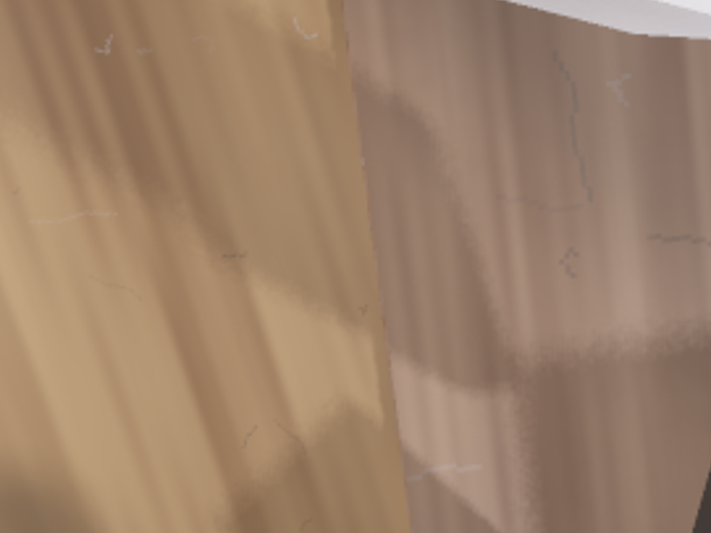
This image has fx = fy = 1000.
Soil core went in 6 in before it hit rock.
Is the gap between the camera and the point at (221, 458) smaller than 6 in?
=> yep
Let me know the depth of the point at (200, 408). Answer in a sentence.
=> The point at (200, 408) sits 5 in from the camera.
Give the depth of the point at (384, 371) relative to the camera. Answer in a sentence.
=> The camera is separated from the point at (384, 371) by 5 in.
